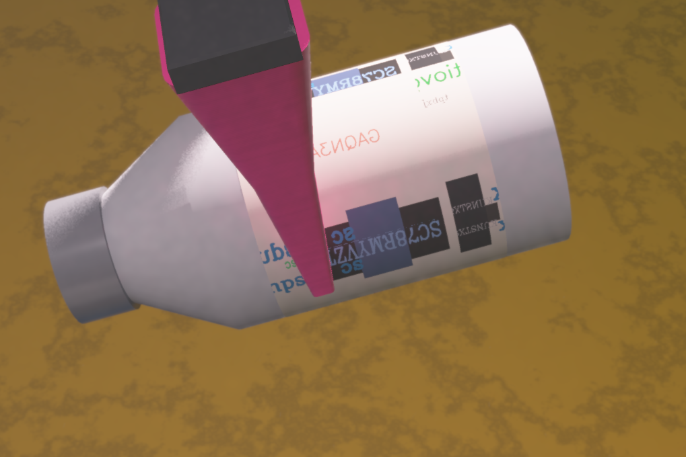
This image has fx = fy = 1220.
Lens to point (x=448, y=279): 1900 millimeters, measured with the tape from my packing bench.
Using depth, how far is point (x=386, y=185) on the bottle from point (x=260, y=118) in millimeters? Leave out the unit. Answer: 61
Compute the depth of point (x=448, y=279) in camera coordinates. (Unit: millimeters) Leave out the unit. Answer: 1900
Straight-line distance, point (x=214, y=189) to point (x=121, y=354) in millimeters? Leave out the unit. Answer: 1546
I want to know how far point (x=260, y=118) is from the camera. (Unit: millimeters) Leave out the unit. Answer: 208
